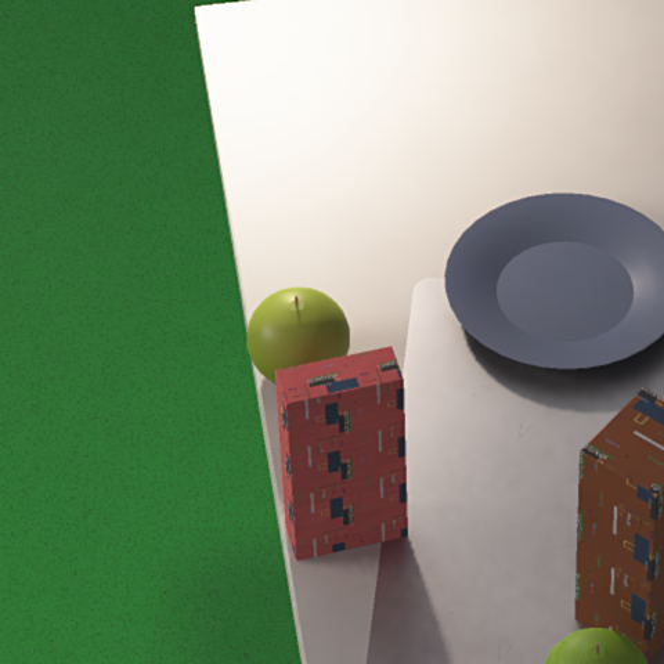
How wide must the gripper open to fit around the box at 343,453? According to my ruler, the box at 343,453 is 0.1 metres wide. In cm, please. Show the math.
True size ≈ 10.0 cm (as stated)
No estimate is needed, so the answer is 10.0 cm.
